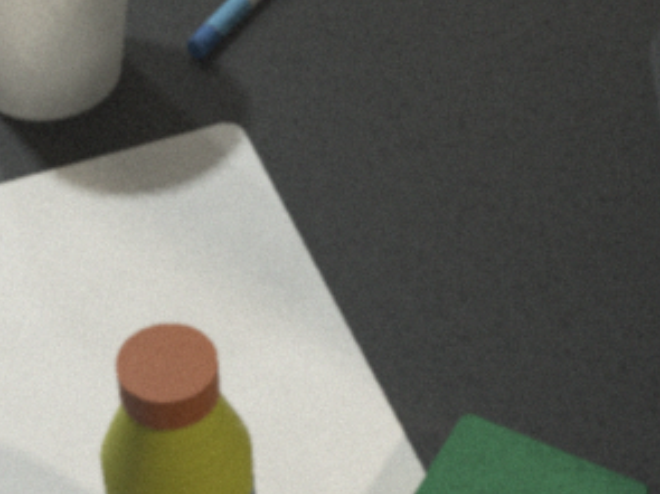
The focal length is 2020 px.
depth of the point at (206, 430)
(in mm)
Roughly 589 mm.
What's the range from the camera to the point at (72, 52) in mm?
Roughly 825 mm.
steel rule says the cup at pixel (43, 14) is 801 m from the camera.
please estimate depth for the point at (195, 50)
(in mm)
I'd estimate 877 mm.
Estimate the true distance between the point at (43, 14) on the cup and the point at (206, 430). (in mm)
They're about 270 mm apart.
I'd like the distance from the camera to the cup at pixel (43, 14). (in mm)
801 m can't be right. It looks like about 801 mm.
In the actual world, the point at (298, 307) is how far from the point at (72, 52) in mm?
147 mm or so.
